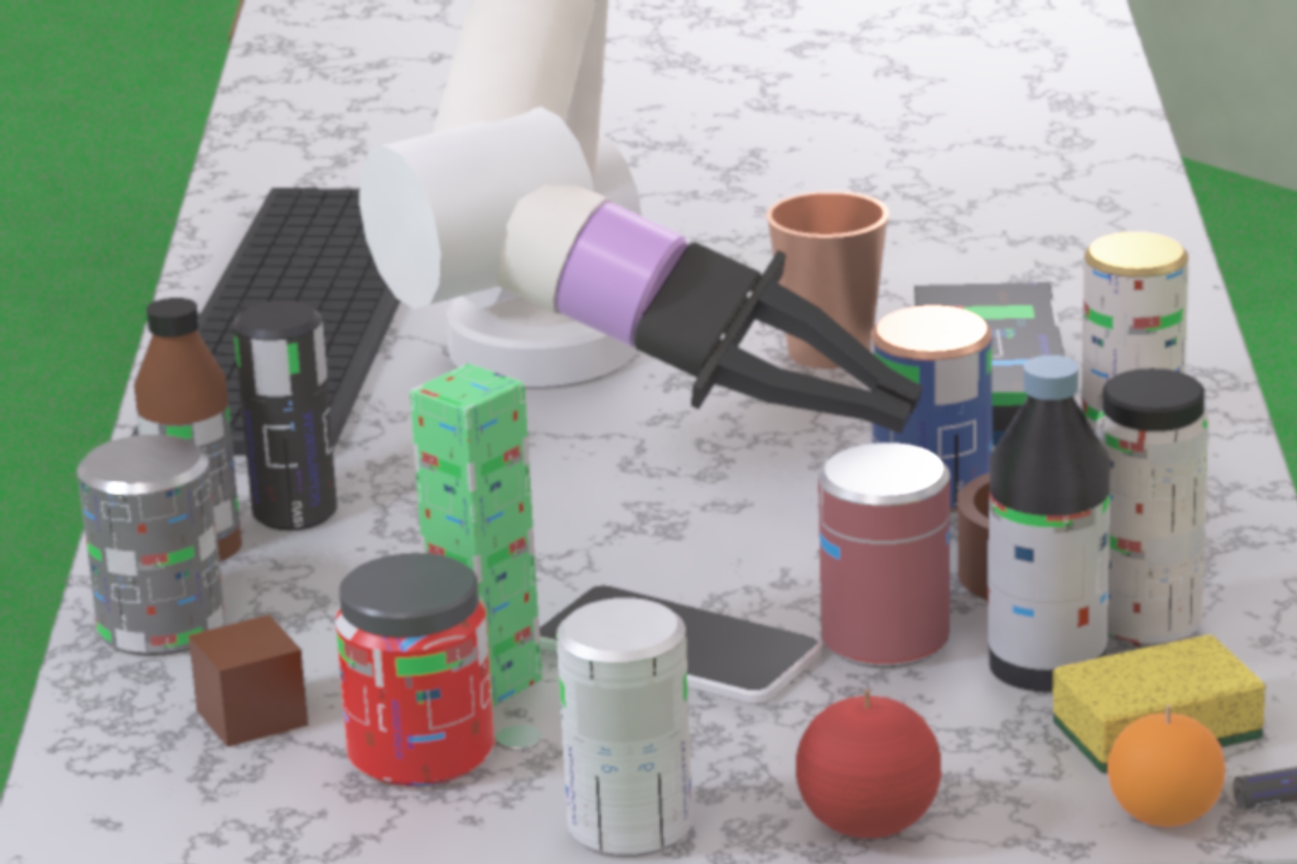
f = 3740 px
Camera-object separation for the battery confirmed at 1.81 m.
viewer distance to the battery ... 1.81 m
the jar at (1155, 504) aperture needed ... 0.05 m
